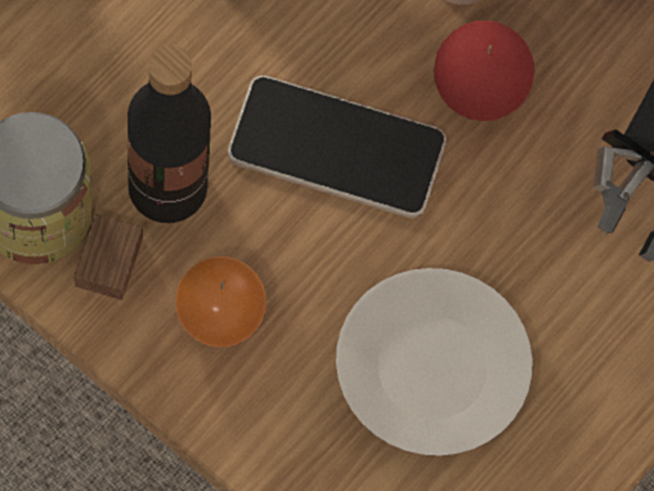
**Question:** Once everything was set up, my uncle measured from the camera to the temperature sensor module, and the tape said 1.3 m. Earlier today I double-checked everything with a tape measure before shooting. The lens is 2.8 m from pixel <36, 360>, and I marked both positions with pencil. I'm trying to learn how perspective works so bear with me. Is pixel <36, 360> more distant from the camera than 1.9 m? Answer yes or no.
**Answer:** Yes

